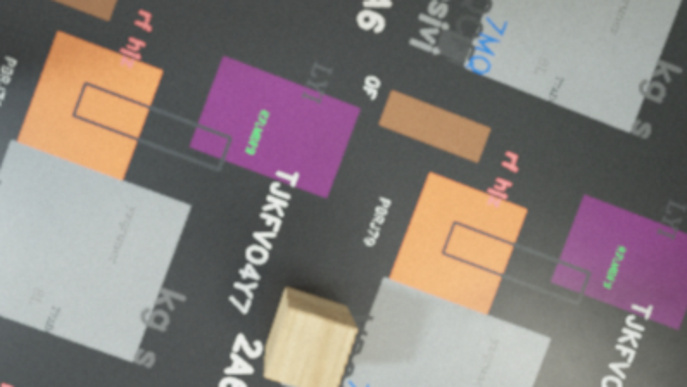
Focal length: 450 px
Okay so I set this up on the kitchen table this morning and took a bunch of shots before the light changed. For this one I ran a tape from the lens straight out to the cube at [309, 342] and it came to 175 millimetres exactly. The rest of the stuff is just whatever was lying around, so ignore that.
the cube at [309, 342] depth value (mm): 175
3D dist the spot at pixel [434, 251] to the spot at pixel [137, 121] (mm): 142
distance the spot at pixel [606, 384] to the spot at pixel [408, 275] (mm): 104
